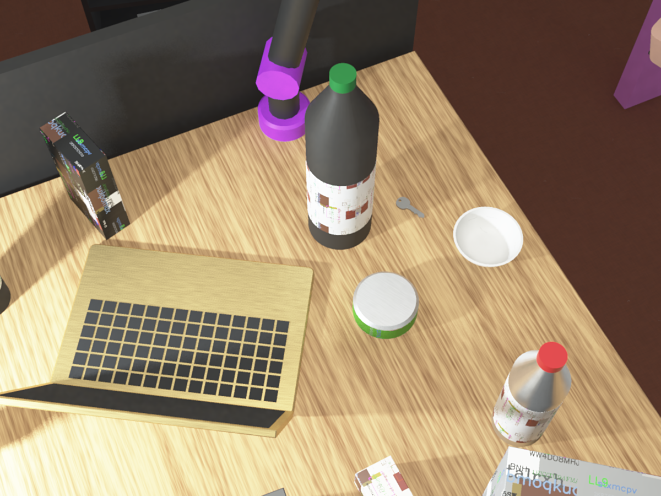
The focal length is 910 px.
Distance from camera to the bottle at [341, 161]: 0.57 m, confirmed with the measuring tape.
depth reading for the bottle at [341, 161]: 0.57 m.
